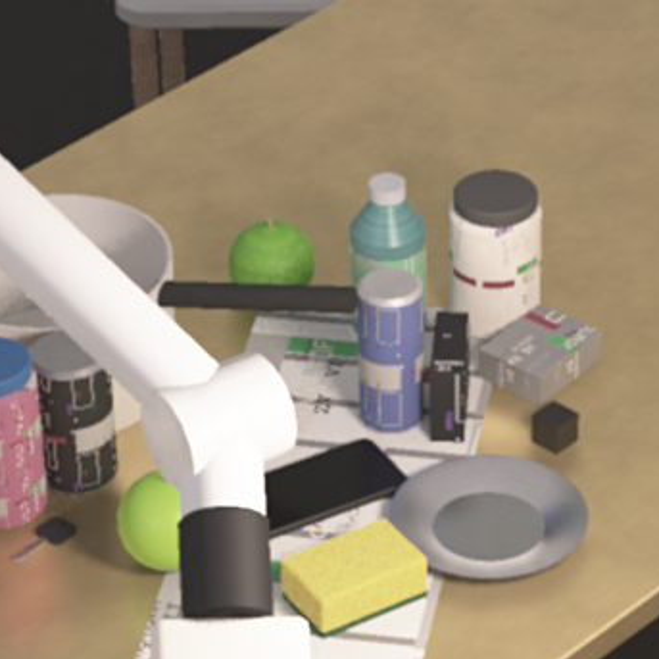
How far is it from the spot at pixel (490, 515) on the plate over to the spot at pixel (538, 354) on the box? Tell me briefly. About 0.6 feet.
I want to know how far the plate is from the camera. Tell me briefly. It's about 9 feet away.
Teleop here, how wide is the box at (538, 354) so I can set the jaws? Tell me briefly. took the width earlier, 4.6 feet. 4.6 feet can't be right. It looks like about 0.3 feet.
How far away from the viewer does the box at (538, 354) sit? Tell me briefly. I'd estimate 9.5 feet.
